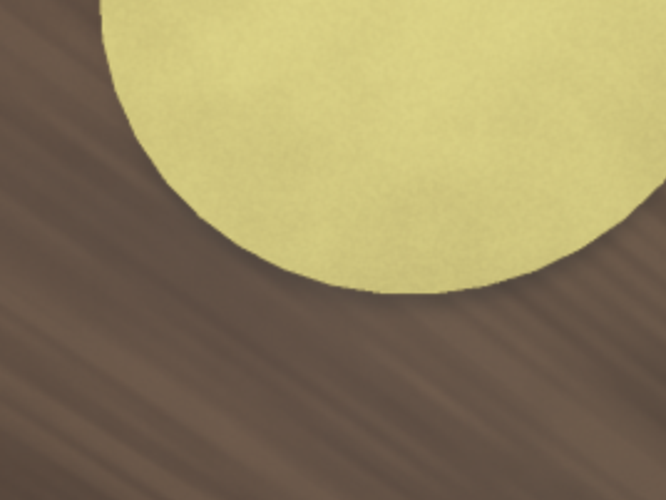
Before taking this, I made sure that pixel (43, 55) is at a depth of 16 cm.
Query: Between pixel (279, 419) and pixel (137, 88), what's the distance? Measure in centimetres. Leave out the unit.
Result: 6
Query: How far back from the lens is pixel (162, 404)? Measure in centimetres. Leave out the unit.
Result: 19
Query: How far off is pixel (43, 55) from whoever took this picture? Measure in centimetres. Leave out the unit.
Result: 16
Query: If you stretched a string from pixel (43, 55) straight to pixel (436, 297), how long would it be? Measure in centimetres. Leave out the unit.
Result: 7
